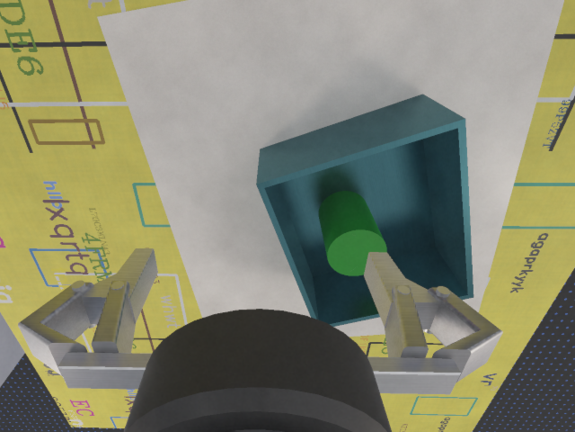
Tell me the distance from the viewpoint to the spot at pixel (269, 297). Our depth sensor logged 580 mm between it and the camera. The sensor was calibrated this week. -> 580 mm
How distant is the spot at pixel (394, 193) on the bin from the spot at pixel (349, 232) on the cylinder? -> 125 mm
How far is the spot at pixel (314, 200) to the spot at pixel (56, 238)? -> 411 mm
